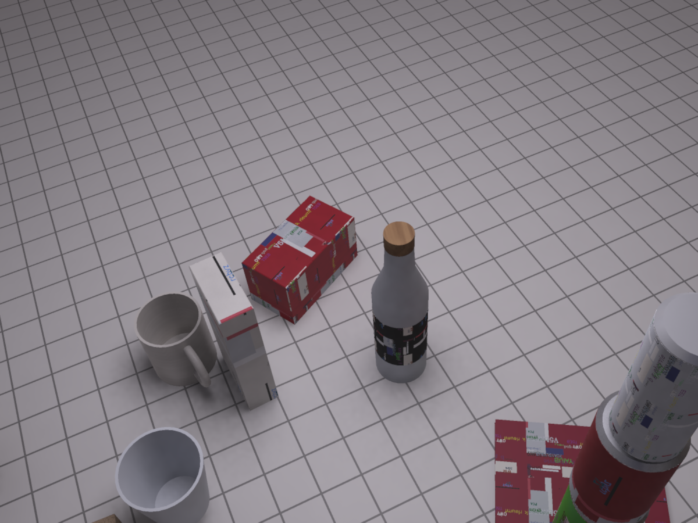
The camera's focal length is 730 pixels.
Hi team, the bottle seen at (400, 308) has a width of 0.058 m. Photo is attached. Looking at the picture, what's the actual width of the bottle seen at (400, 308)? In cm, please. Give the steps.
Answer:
Real size ~ 5.8 cm (your figure)
Answer: 5.8 cm
